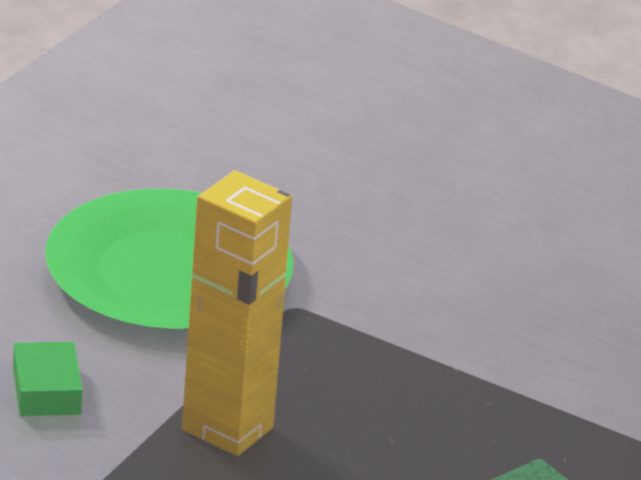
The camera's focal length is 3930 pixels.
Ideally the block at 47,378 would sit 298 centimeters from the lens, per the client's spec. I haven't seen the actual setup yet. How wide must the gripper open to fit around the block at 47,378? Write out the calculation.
Depth: about 251.6 cm
Endpoints: (14, 379), (80, 378)
Apparent size = sqrt((80 - 14)^2 + (379 - 378)^2) = 66 px
True size = depth * apparent size / focal length = 251.6 * 66 / 3930 = 4.2 cm
